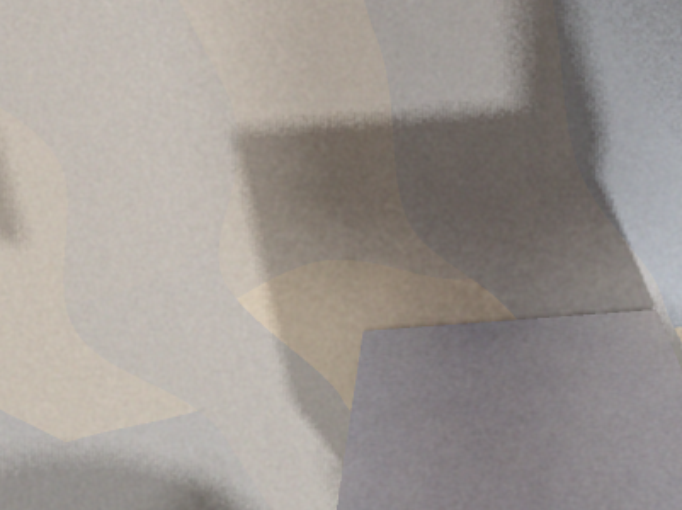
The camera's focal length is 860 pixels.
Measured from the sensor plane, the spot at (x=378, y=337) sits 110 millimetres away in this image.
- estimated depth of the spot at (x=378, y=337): 110 millimetres
